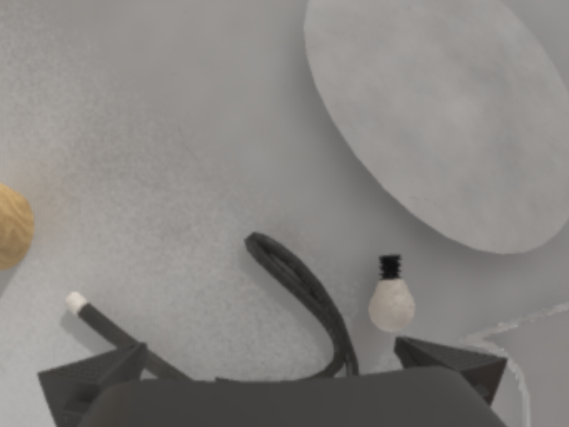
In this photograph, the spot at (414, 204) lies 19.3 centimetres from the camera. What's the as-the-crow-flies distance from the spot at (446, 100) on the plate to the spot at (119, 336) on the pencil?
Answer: Straight line: 26.7 centimetres.
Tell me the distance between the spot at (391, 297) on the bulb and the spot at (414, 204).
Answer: I get 5.6 centimetres.
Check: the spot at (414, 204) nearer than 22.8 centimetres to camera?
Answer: Yes.
